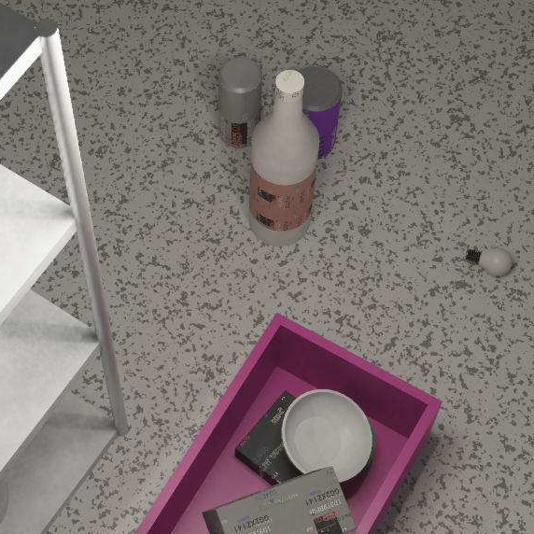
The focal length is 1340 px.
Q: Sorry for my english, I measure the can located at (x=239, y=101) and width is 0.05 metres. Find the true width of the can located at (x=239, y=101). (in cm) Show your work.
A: Physical size: about 5.0 cm, as given
There's nothing to calculate: the width is 5.0 cm.
